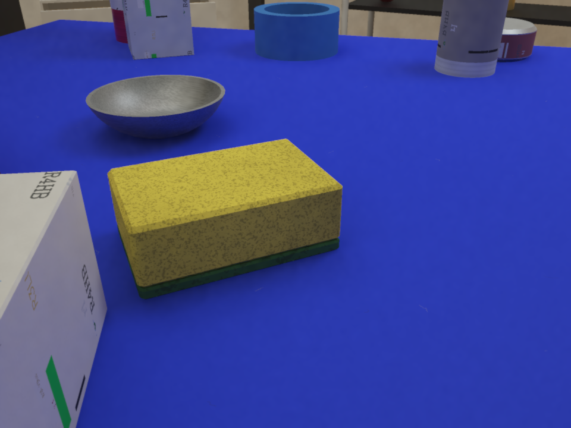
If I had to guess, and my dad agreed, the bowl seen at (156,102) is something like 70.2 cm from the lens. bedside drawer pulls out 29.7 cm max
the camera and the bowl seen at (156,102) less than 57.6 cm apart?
Yes
